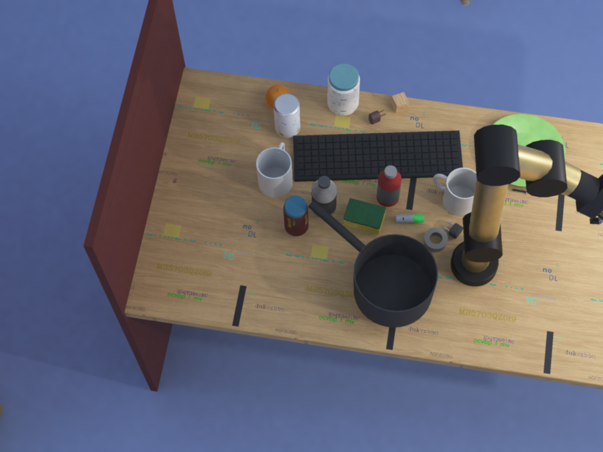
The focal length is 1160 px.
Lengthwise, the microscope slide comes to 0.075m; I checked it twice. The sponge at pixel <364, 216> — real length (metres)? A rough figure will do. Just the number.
0.1
